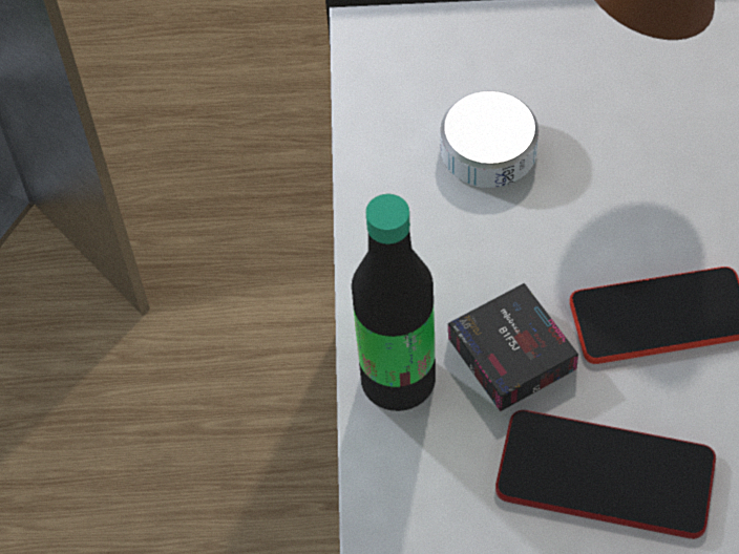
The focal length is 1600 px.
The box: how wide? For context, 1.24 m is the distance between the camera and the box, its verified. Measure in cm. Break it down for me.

Depth ≈ 124.0 cm (given)
Endpoints: (473, 373), (550, 319)
Apparent size = sqrt((550 - 473)^2 + (373 - 319)^2) = 94 px
True size = depth * apparent size / focal length = 124.0 * 94 / 1600 = 7.3 cm
